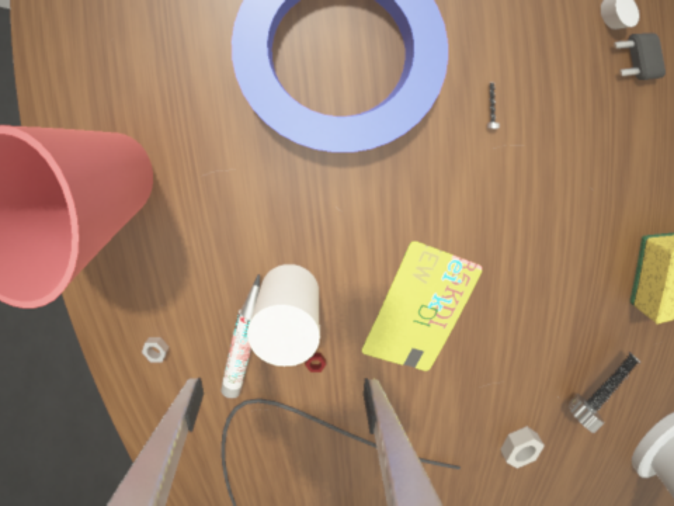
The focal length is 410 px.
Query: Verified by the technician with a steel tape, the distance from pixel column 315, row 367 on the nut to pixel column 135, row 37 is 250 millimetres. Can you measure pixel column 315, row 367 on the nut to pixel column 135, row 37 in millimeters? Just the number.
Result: 250
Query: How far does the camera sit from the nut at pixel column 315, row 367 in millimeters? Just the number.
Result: 281
